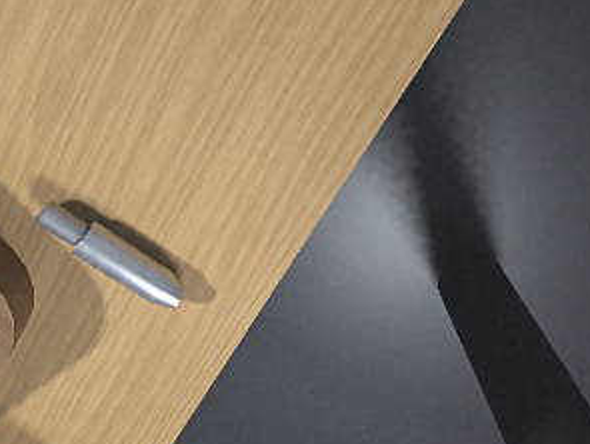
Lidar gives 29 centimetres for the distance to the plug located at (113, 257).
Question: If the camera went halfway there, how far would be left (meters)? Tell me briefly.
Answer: It works out to 0.145 m.

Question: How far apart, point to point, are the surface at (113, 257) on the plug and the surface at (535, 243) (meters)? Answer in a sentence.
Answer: The surface at (113, 257) on the plug and the surface at (535, 243) are 1.142 m apart.

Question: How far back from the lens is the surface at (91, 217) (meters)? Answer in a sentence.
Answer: The camera is separated from the surface at (91, 217) by 0.299 m.

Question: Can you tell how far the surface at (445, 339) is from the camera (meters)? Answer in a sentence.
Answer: The surface at (445, 339) has a depth from the camera of 1.391 m.

